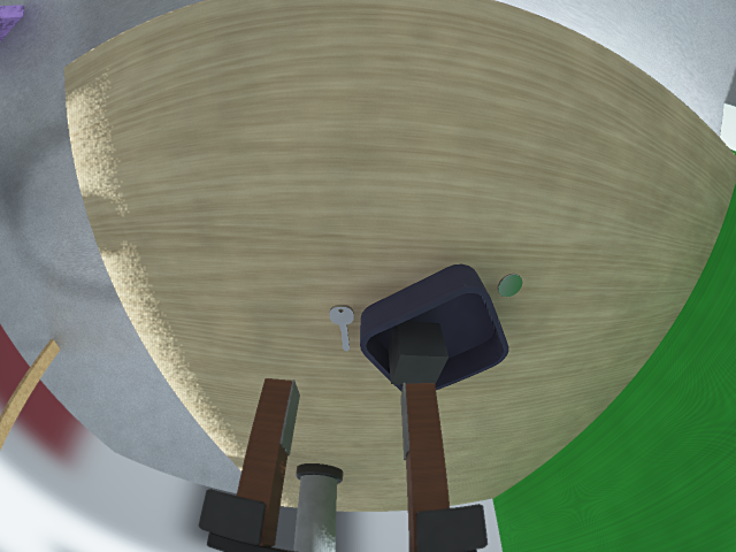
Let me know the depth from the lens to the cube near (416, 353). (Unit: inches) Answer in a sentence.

I'd say 8.1 inches.

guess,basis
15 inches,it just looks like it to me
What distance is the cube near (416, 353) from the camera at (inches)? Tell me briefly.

Somewhere near 8.1 inches.

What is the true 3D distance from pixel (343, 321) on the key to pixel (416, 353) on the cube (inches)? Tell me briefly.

Close to 2.6 inches.

